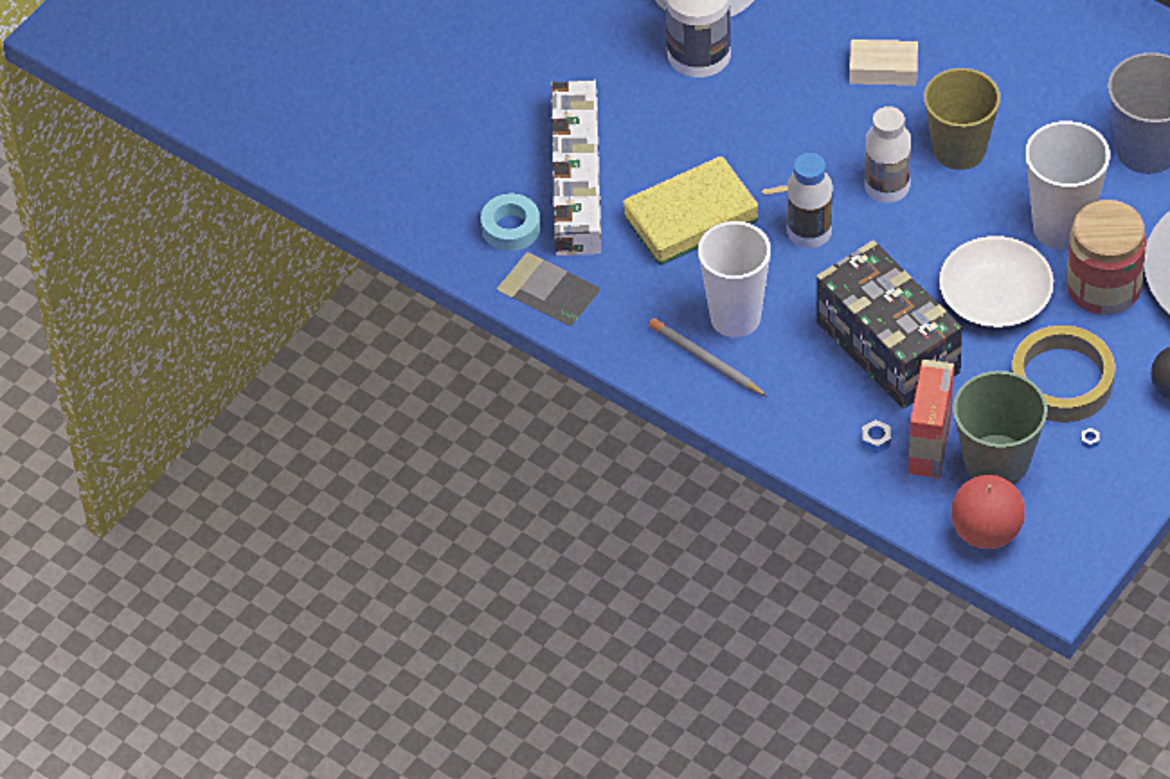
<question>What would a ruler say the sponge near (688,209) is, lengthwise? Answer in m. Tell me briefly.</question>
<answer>0.12 metres.</answer>
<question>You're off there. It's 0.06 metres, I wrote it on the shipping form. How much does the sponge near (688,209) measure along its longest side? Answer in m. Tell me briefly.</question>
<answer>0.06 metres.</answer>
